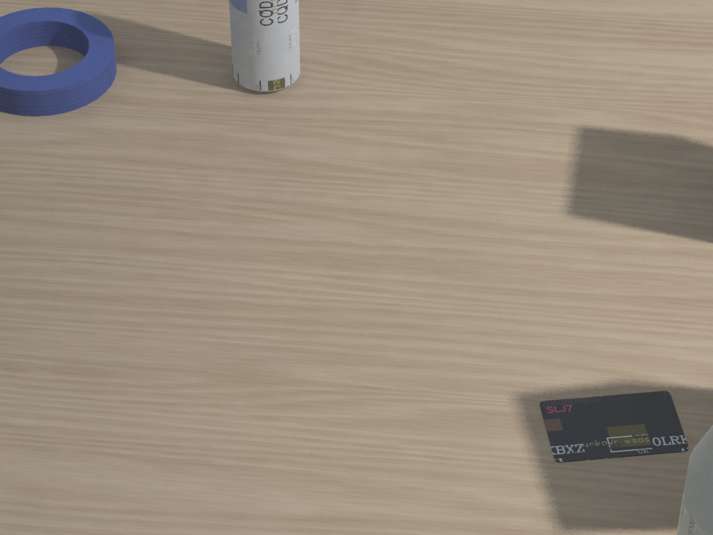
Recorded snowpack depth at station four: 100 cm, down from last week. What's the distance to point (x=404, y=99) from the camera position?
Roughly 147 cm.
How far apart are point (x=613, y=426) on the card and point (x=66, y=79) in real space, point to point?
Roughly 52 cm.
